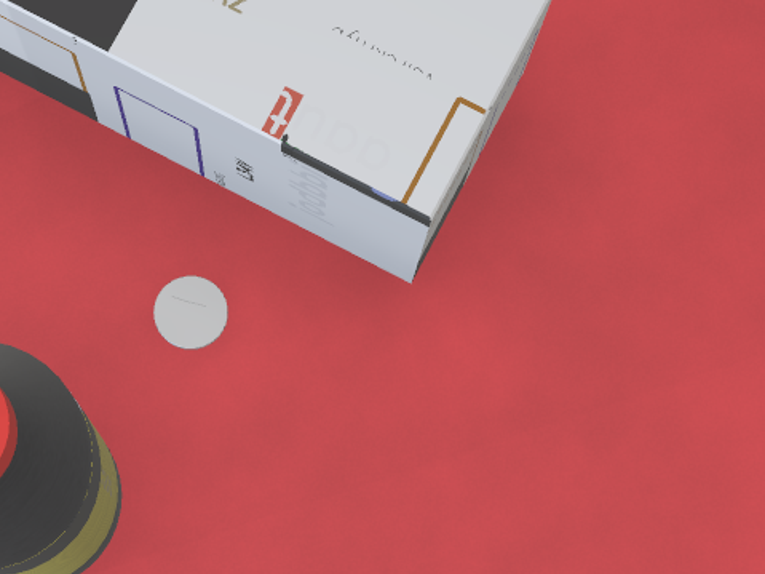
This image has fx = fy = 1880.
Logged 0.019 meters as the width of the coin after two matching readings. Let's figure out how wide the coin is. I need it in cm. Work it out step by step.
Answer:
True size ≈ 1.9 cm (given)
There's nothing to calculate: the width is 1.9 cm.
